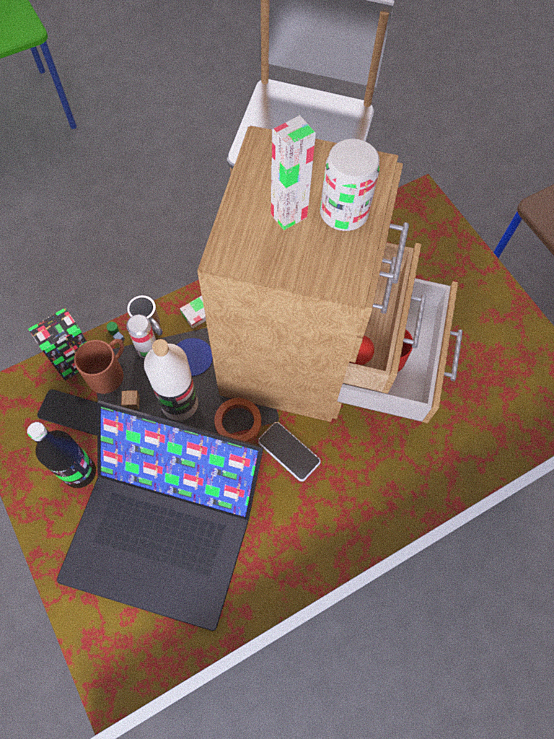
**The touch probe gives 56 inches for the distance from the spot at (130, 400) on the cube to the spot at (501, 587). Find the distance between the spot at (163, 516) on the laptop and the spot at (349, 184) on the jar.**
The segment joining the spot at (163, 516) on the laptop and the spot at (349, 184) on the jar has a length of 33.7 inches.

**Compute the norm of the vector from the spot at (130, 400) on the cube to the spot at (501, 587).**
Measured point to point, the spot at (130, 400) on the cube and the spot at (501, 587) are 56 inches apart.

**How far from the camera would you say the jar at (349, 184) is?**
The depth of the jar at (349, 184) is 38.9 inches.

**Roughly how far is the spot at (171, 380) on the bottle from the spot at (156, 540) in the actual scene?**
The segment joining the spot at (171, 380) on the bottle and the spot at (156, 540) has a length of 14.8 inches.

